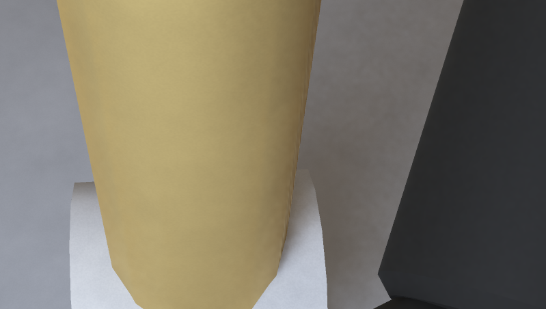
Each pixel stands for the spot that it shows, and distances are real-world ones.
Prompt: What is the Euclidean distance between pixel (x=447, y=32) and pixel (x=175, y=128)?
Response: 21.3 inches.

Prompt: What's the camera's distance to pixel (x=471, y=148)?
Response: 5.7 inches.

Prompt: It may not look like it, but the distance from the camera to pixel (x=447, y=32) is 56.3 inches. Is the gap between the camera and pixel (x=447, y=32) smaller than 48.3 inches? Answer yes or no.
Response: No.

